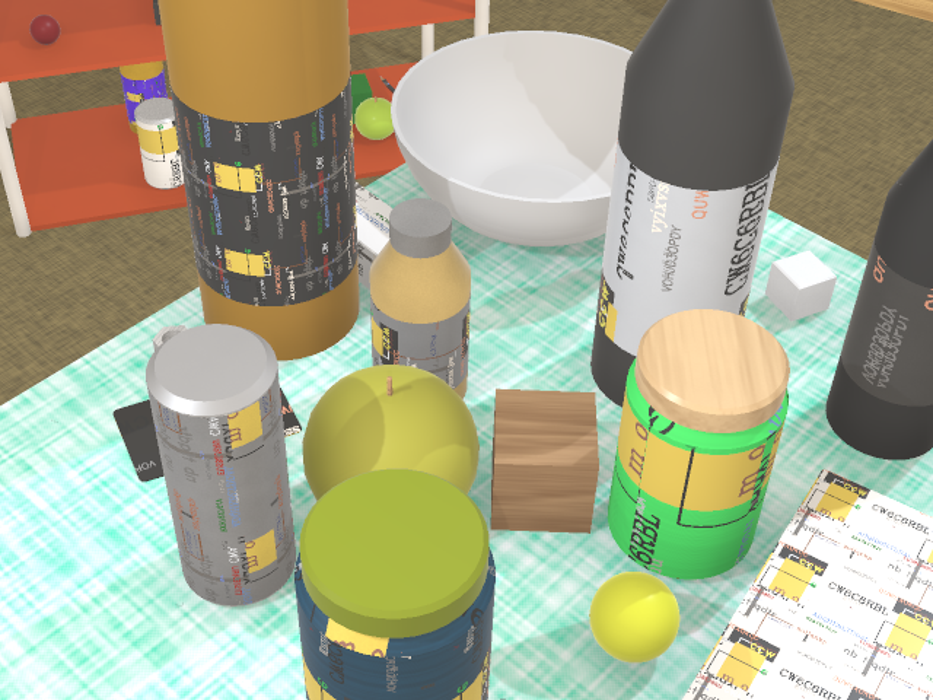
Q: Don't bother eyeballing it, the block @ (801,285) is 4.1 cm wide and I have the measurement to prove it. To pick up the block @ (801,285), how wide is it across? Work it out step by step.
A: True size: about 4.1 cm (your figure)
No estimate is needed, so the answer is 4.1 cm.
